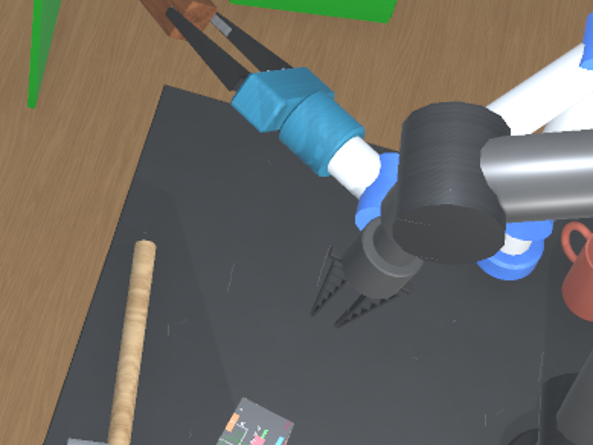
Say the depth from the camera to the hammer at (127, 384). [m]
Estimated at 2.06 metres.
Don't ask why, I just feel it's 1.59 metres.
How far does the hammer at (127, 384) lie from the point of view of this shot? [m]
Looks like 2.06 metres.
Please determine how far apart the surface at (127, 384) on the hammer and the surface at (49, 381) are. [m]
Roughly 0.92 metres in a straight line.
